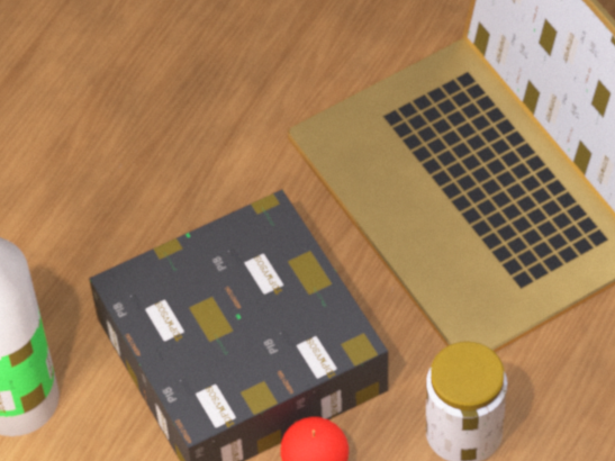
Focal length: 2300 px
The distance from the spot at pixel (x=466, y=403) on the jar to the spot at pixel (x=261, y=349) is 0.22 m.
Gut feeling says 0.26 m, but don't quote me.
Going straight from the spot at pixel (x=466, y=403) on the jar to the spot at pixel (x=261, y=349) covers 0.22 m.
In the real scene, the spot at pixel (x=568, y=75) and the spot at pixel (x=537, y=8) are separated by 0.08 m, point to point.
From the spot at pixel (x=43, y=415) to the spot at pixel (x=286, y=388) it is 0.25 m.
